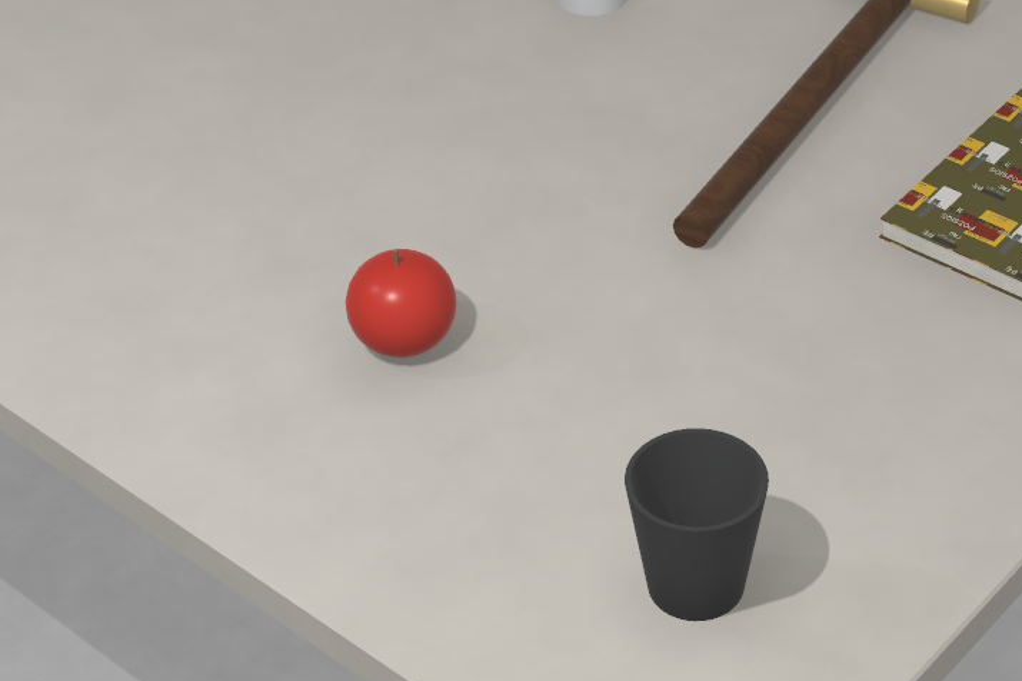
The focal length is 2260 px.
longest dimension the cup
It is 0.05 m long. 0.05 m
